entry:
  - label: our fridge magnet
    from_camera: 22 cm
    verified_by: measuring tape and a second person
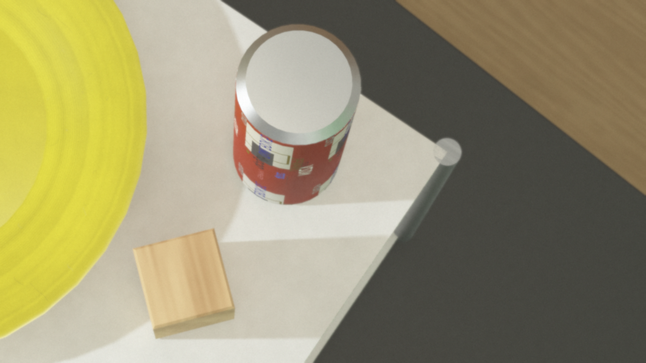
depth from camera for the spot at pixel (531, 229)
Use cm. 106.8 centimetres.
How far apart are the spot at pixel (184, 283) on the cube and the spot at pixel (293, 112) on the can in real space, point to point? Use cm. 12 centimetres.
